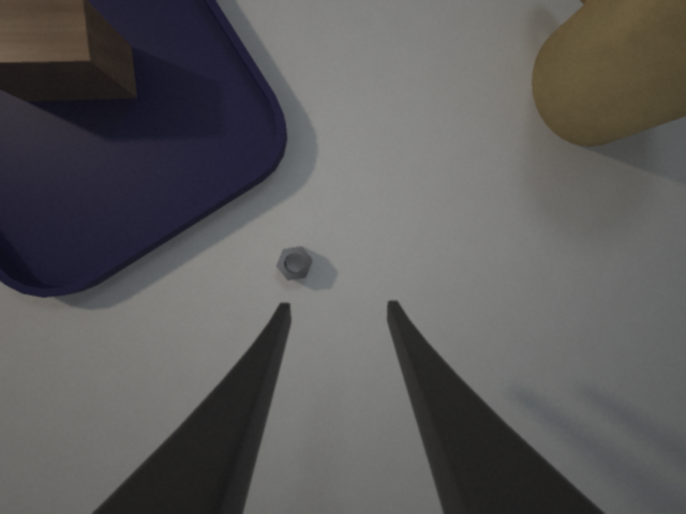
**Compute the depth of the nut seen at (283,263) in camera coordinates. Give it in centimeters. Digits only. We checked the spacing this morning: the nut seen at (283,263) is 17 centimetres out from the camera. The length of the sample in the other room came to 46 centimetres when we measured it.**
17

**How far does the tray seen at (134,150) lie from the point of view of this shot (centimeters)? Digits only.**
16.7

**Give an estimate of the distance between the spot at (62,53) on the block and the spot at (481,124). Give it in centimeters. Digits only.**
22.5

